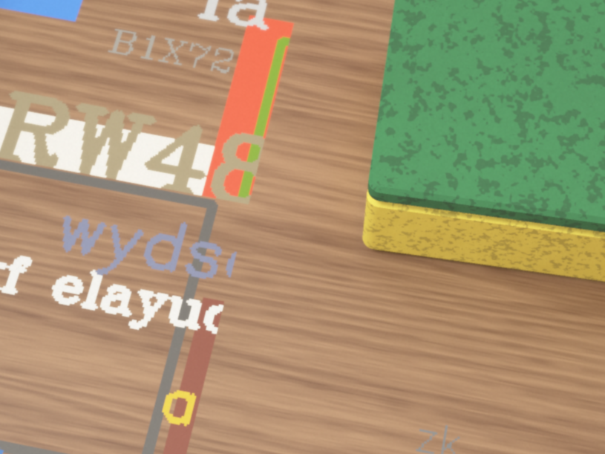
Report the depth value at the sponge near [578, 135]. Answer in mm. 255 millimetres.
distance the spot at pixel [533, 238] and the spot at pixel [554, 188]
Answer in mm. 14 millimetres.
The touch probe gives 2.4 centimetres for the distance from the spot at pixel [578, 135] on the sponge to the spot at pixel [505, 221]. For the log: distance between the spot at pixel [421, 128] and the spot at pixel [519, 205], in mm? 27 millimetres.
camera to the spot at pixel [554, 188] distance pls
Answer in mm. 255 millimetres.
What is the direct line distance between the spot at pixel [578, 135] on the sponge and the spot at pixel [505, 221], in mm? 24 millimetres.
